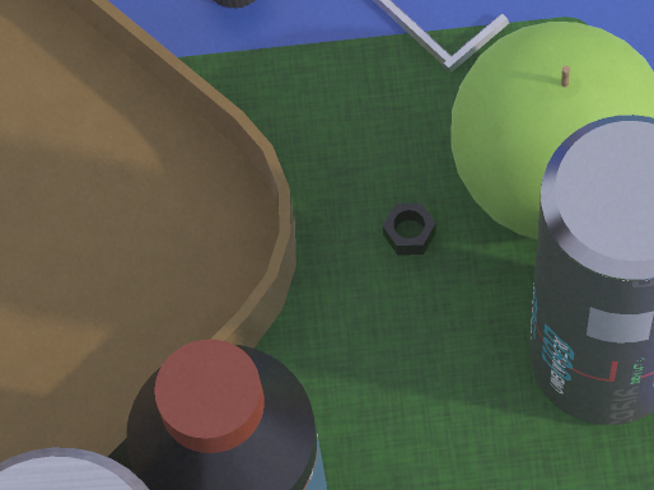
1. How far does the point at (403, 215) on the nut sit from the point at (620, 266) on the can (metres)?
0.162 m
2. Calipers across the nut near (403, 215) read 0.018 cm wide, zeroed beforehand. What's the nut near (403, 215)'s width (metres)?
0.018 cm can't be right. It looks like about 0.018 m.
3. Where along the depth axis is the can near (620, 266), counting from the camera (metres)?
0.65 m
